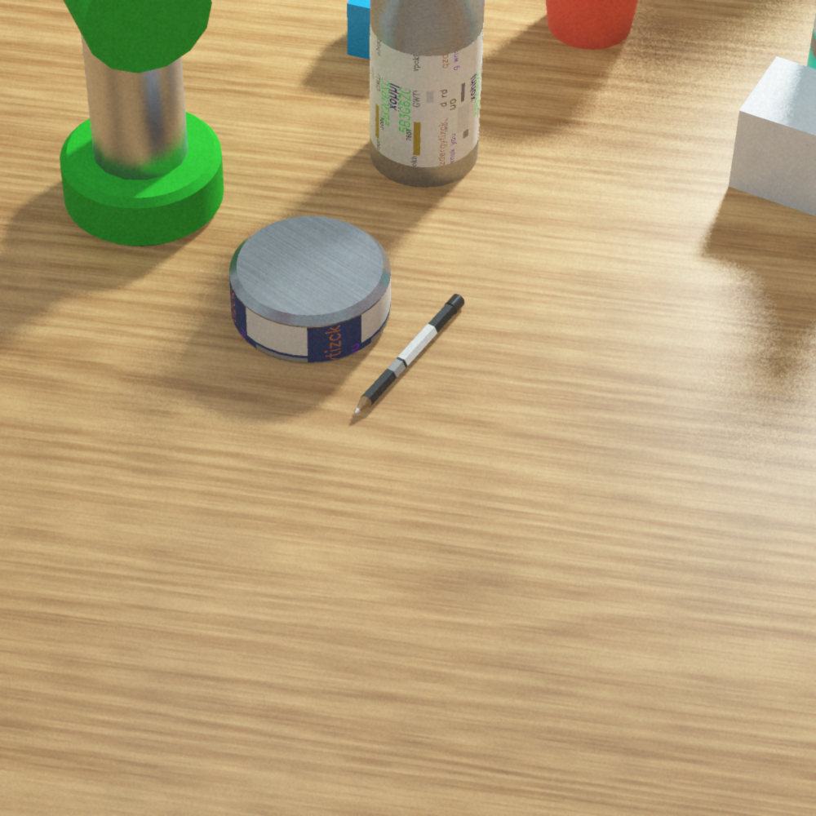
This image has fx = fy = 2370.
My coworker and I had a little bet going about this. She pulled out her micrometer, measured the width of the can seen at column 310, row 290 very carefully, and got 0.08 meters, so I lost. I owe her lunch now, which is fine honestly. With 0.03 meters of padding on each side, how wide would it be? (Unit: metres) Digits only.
0.14
